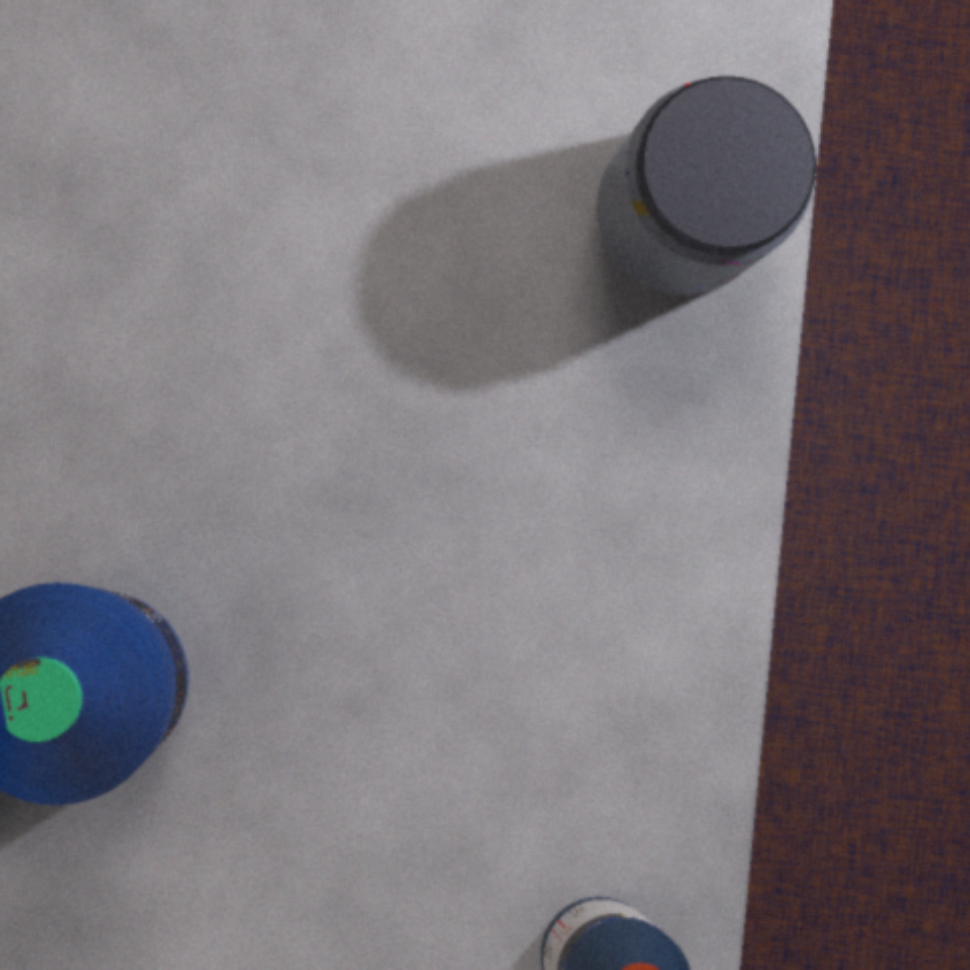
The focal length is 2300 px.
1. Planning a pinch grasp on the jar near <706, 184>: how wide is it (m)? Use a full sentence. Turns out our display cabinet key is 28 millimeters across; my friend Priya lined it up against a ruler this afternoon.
The jar near <706, 184> has a width of 0.082 metres.
